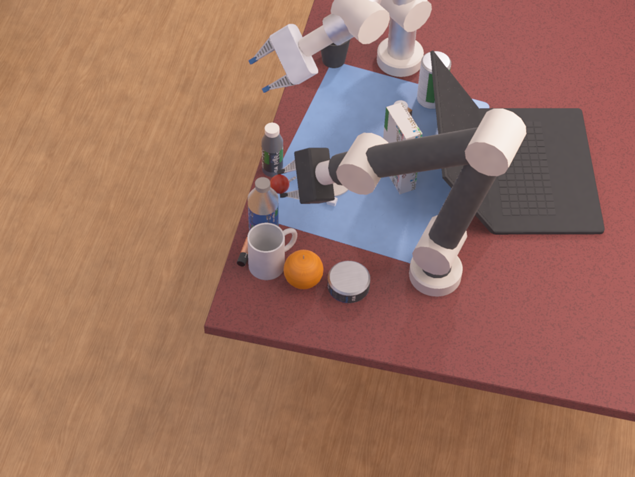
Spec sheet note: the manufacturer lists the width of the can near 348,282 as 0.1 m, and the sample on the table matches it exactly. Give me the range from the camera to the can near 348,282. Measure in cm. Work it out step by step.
Real size ≈ 10.0 cm, as given
Endpoints: (327, 281), (369, 281)
Apparent size = 369 - 327 = 42 px
Focal length ≈ 1290 px
Distance = focal length × real size / apparent size = 1290 × 10.0 / 42 = 307.1 cm
